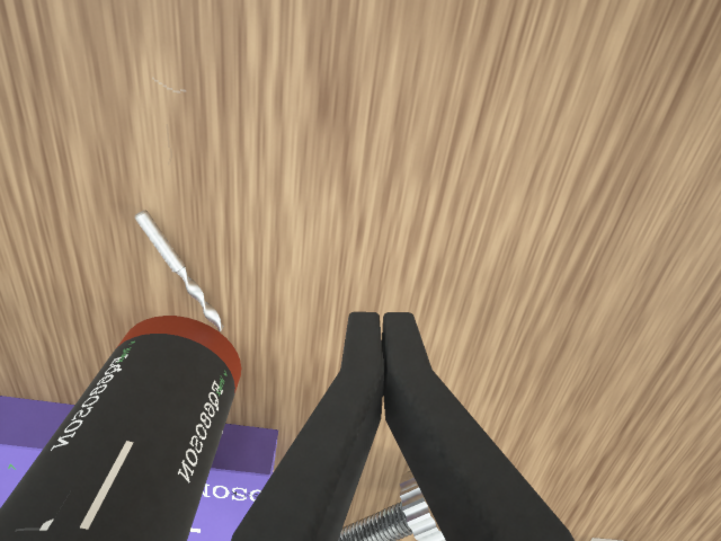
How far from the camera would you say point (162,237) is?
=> 20.5 cm
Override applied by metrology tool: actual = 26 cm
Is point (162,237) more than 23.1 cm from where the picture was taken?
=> Yes
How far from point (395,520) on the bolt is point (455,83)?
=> 32.1 cm
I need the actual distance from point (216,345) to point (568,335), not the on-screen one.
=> 23.6 cm
